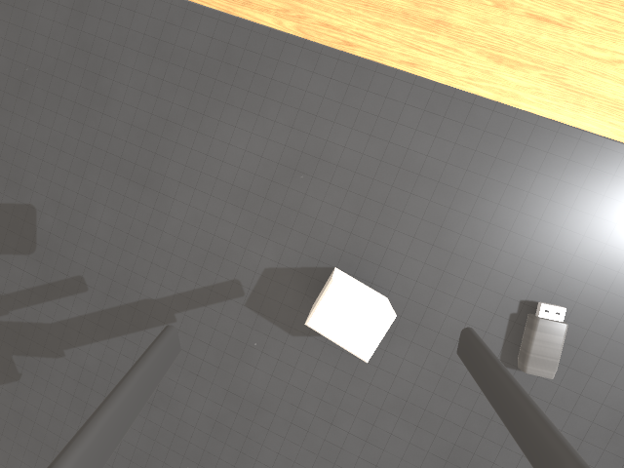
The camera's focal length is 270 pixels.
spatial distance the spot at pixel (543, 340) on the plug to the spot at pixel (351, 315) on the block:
0.122 metres
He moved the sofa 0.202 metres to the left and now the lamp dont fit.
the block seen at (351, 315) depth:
0.148 metres
